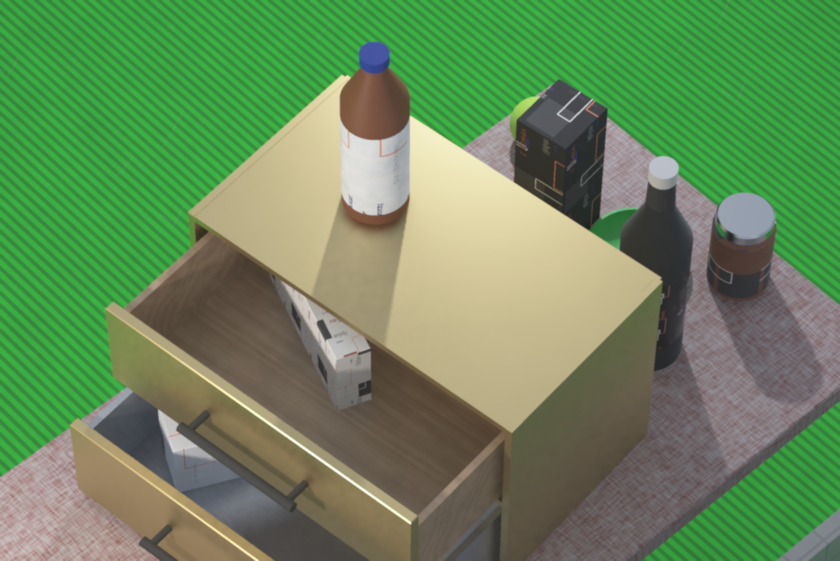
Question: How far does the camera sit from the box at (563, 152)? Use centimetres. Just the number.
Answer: 358

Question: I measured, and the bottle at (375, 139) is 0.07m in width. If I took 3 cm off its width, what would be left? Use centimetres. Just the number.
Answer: 4

